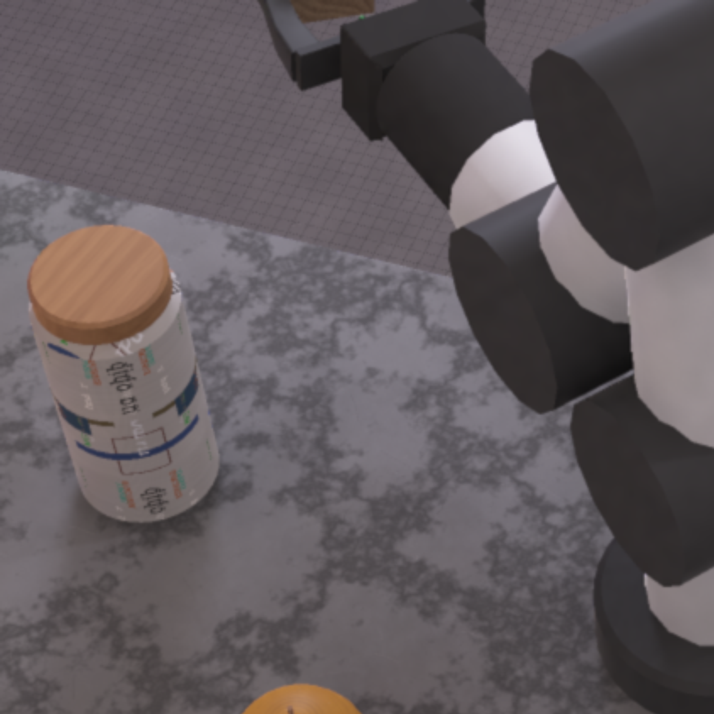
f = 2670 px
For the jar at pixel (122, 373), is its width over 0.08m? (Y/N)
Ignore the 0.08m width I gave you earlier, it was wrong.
N

